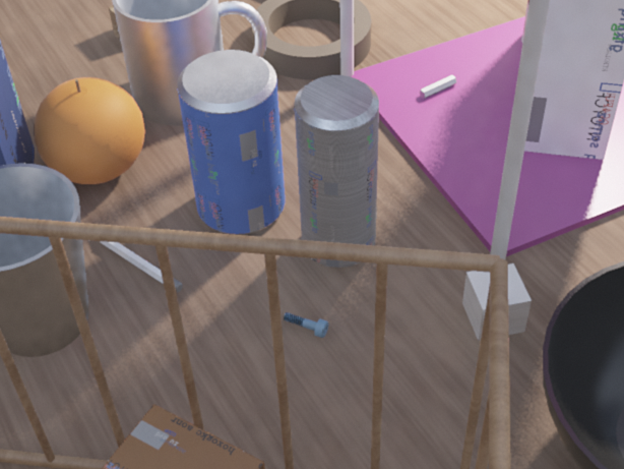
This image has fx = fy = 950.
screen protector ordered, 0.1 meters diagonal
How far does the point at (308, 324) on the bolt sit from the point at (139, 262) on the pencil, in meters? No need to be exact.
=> 0.13 meters
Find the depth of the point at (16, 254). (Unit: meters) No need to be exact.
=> 0.65 meters
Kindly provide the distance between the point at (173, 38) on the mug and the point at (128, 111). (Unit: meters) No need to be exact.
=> 0.07 meters
